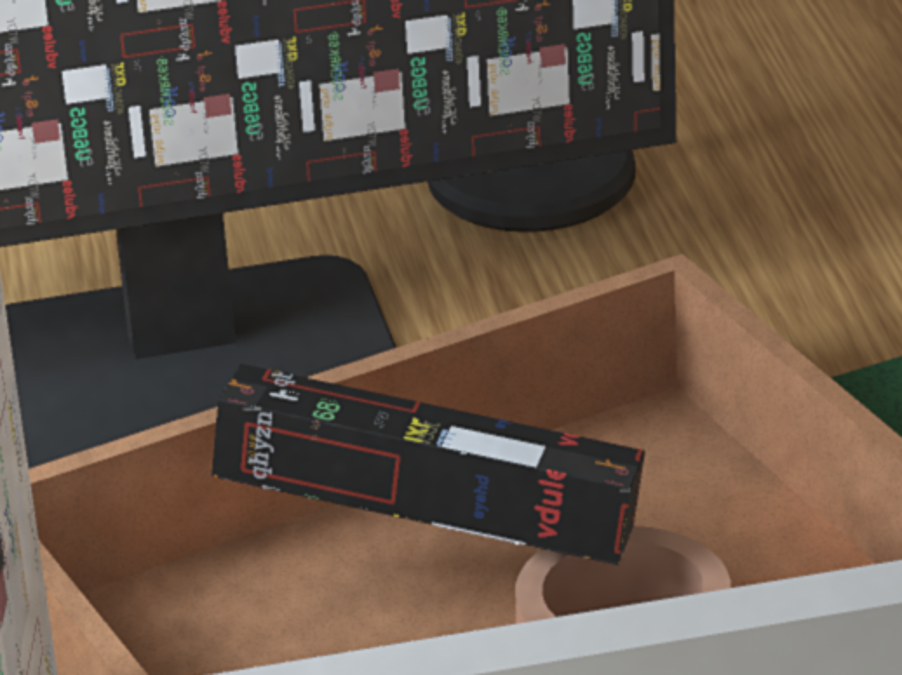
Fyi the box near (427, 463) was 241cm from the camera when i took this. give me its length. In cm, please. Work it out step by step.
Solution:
Depth = 241.0 cm, as given
Endpoints: (216, 418), (635, 508)
Size in pixels = sqrt((635 - 216)^2 + (508 - 418)^2) = 429 px
Focal length: about 3710 px
True size = depth * size in pixels / focal length = 241.0 * 429 / 3710 = 27.9 cm
